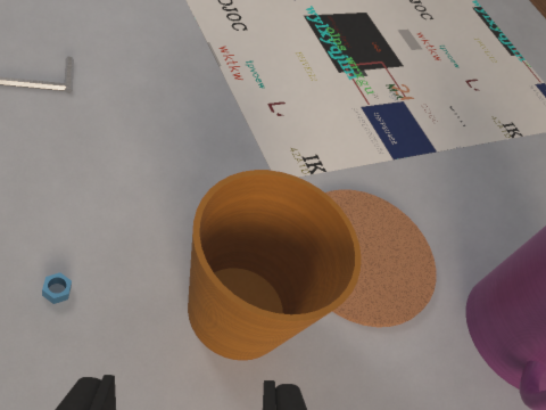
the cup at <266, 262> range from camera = 33.9cm
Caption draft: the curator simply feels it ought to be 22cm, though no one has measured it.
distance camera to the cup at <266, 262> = 33.9cm
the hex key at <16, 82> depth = 37.4cm
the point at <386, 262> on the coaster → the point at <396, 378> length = 7.2cm
